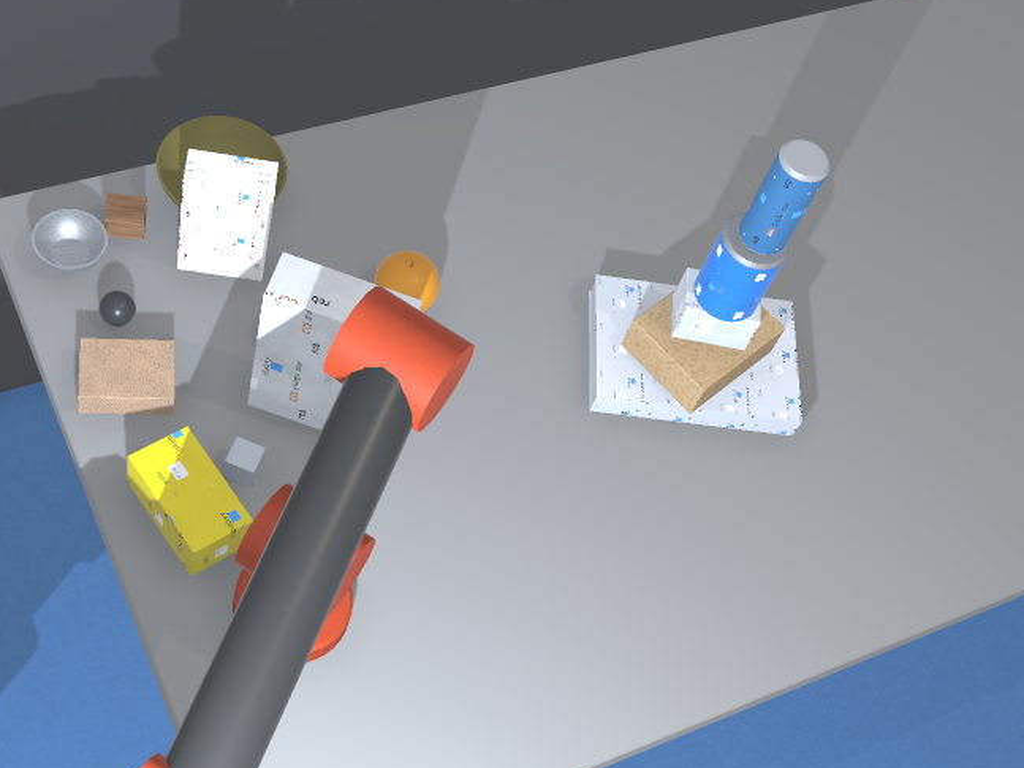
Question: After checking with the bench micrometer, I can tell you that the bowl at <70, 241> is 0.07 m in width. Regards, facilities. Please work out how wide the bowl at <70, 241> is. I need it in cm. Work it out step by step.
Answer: Physical size = 7.0 cm, as given
Answer: 7.0 cm
